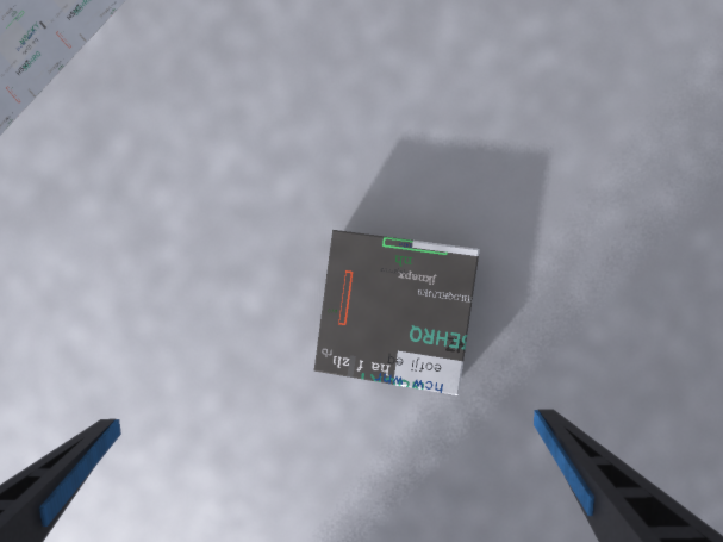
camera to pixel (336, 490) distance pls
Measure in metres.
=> 0.285 metres
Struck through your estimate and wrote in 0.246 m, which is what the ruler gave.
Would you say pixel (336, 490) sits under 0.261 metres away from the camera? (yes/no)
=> Yes
